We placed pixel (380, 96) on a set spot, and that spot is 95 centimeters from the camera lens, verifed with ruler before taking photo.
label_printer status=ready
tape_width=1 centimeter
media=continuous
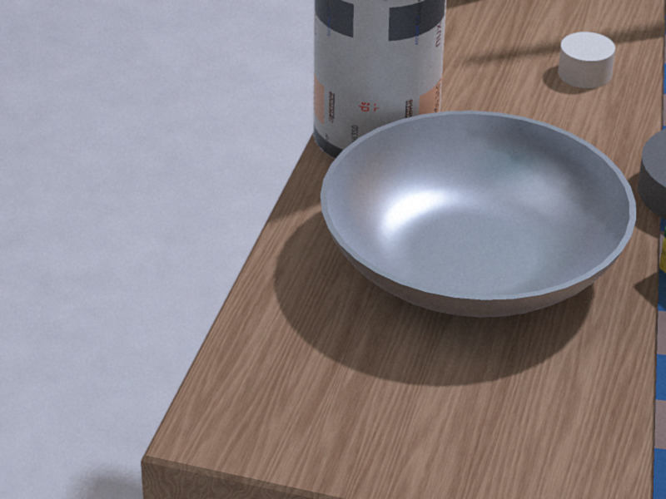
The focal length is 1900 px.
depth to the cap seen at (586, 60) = 104 centimeters
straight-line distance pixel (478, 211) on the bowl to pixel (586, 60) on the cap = 14 centimeters
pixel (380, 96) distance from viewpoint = 95 centimeters
